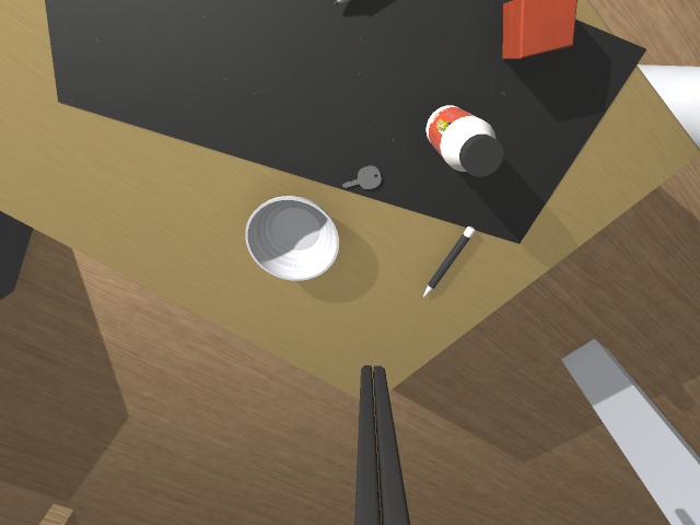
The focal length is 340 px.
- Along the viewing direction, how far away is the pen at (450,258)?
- 17 inches
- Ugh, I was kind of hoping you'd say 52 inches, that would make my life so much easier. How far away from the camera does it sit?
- 17 inches
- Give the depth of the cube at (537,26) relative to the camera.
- 11 inches
